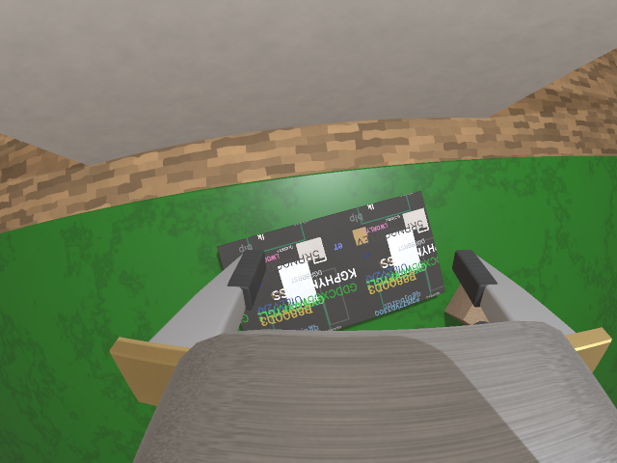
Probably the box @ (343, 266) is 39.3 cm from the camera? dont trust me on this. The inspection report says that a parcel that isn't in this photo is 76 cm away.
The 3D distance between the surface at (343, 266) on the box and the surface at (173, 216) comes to 20.1 cm.
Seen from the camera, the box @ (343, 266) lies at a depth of 33.2 cm.
